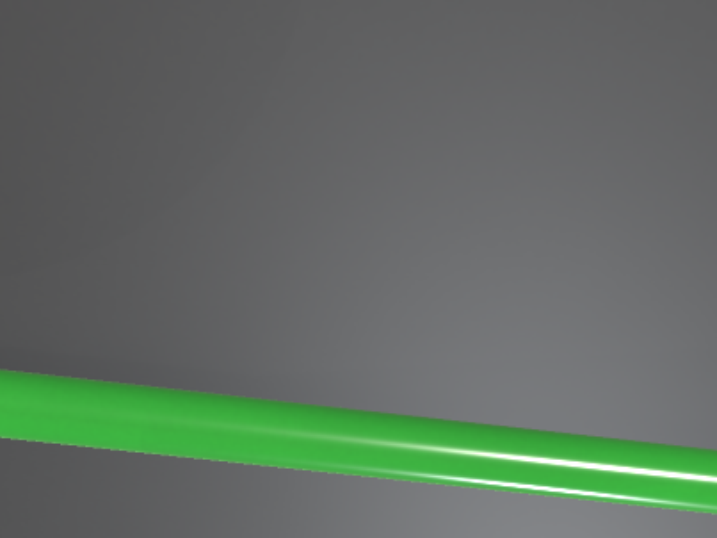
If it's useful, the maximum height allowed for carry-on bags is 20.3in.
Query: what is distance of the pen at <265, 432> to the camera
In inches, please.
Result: The distance between the lens and the pen at <265, 432> is 5in.
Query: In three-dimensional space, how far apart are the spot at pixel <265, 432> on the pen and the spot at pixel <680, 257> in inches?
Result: In the real scene, the spot at pixel <265, 432> on the pen and the spot at pixel <680, 257> are separated by 1.9in, point to point.
